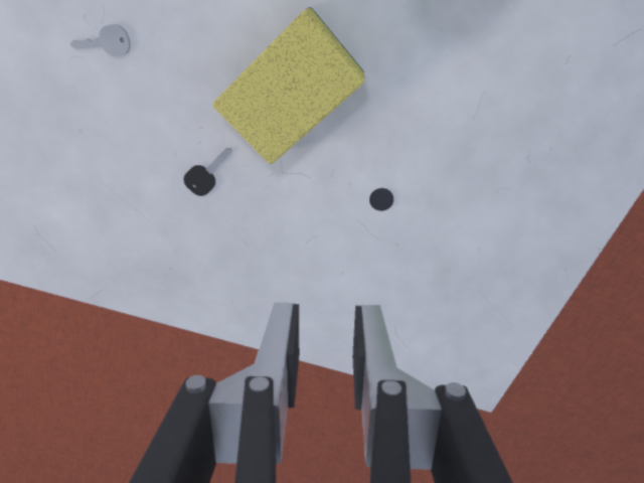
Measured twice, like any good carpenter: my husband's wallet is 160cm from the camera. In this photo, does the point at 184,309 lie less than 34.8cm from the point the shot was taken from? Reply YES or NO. NO
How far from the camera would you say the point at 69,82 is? Approximately 39.9cm
